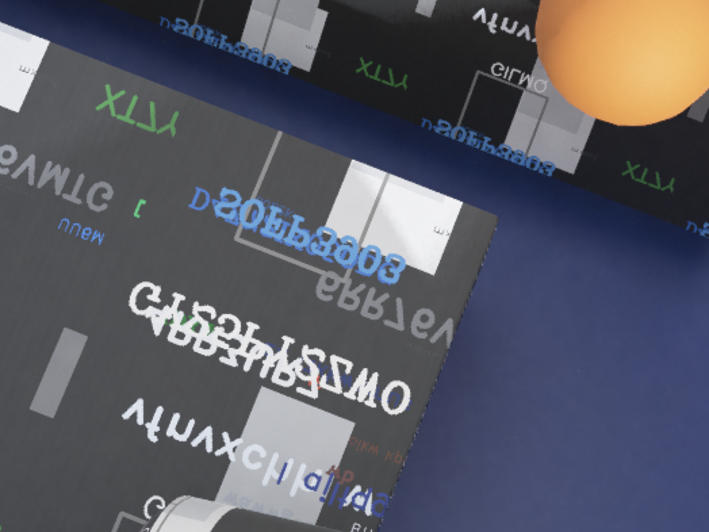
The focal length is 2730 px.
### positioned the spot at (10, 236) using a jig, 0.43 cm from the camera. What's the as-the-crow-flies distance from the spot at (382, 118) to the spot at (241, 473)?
18.4 cm

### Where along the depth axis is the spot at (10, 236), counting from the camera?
It looks closer to 89.4 cm, so I'd double-check that 0.43 cm.

